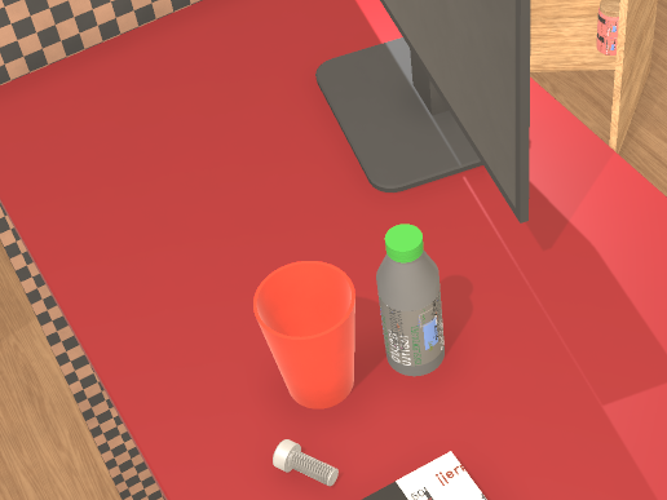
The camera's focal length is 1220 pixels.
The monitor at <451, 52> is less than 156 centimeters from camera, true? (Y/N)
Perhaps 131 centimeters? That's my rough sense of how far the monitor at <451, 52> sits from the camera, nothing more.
Y.
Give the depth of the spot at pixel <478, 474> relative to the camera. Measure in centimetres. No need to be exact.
99 centimeters.
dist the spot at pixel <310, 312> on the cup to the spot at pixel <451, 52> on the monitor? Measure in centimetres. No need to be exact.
26 centimeters.
